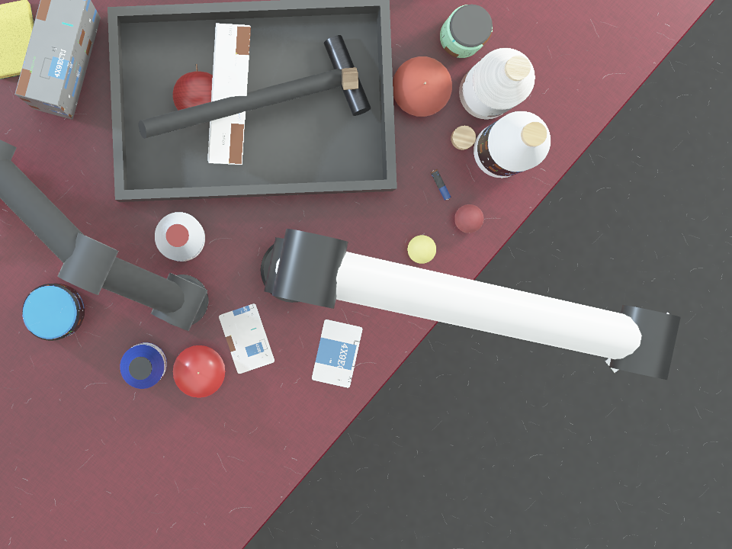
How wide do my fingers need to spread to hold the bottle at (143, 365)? Around 0.06 meters
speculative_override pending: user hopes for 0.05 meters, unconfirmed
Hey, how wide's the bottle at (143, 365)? Around 0.06 meters
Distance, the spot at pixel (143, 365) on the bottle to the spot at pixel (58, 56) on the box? Around 0.42 meters
